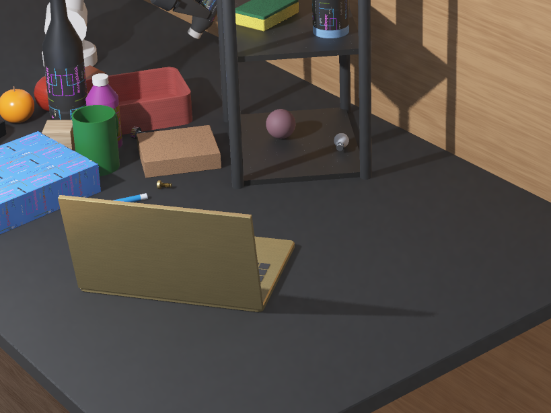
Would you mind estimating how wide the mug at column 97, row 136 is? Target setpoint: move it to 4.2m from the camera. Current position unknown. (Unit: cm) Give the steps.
Depth ≈ 266.1 cm
Edge pixels: (75, 142), (116, 138)
Size in pixels = √((116 − 75)² + (142 − 138)²) = 41 px
Focal length ≈ 1450 px
True size = depth × size in pixels ÷ focal length = 266.1 × 41 ÷ 1450 = 7.5 cm
